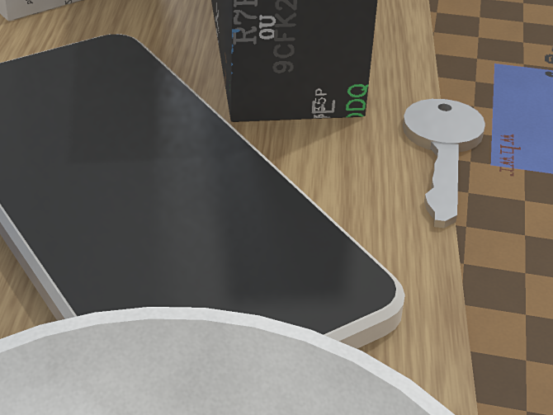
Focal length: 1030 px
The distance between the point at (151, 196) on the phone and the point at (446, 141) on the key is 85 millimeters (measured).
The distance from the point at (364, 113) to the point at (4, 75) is 104 millimeters.
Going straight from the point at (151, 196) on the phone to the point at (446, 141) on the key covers 85 millimeters.
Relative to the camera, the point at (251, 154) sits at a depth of 266 millimeters.
